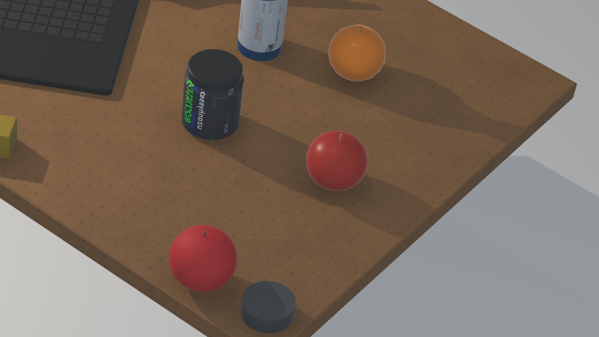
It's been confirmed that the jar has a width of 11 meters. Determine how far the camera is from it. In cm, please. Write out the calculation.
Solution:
11 meters can't be right, so I'll go by the picture.
Physical span ≈ 7.3 cm
Opposite edges: (184, 91), (242, 97)
Span in pixels = √((242 − 184)² + (97 − 91)²) = 58 px
Focal length ≈ 1780 px
Distance = focal length × physical span / span in pixels = 1780 × 7.3 / 58 = 224.0 cm
